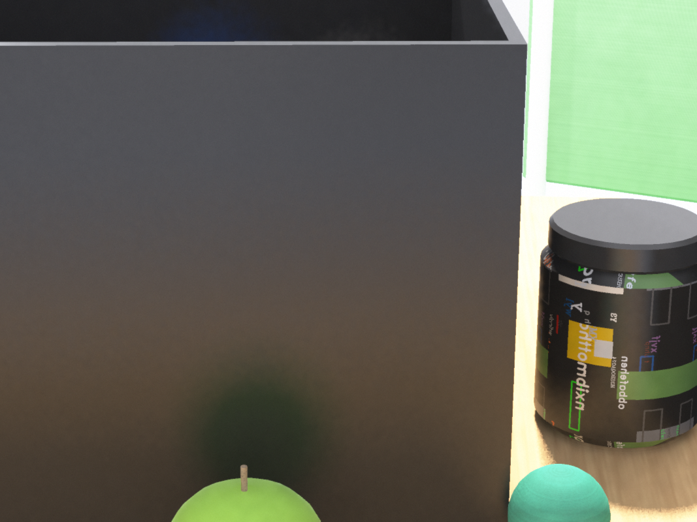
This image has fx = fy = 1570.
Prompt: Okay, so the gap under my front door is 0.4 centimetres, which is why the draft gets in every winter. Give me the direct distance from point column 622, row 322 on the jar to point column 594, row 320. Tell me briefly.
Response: approx 1.4 centimetres

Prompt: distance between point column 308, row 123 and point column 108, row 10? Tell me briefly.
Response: About 31.6 centimetres.

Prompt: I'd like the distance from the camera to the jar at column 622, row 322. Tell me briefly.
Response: Roughly 74 centimetres from the viewpoint.

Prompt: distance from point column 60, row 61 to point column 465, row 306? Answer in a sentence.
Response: It's about 18.8 centimetres.

